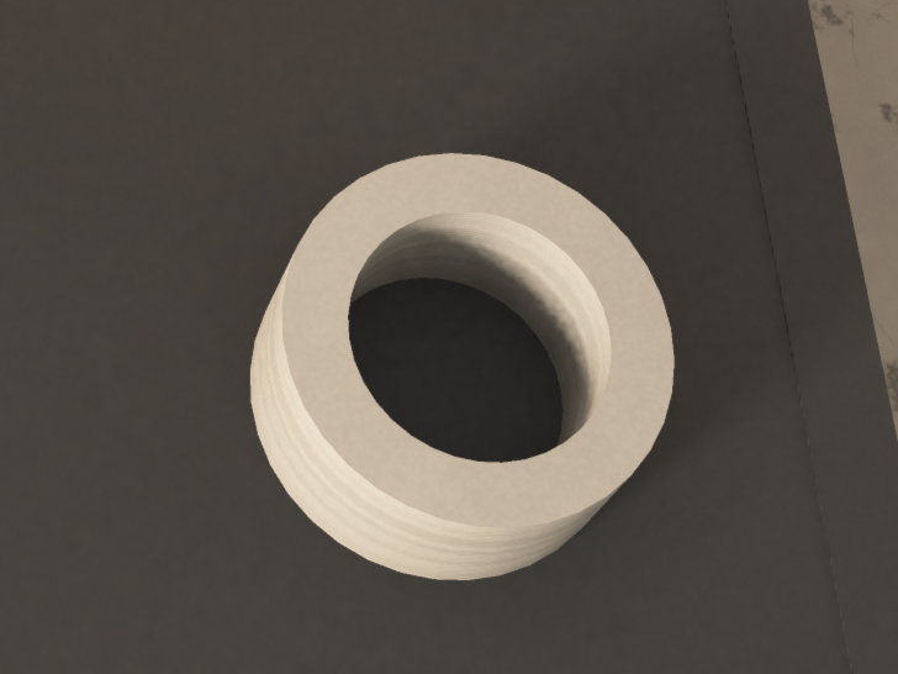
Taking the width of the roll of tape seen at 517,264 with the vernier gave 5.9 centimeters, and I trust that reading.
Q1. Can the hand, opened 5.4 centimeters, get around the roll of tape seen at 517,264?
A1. nope

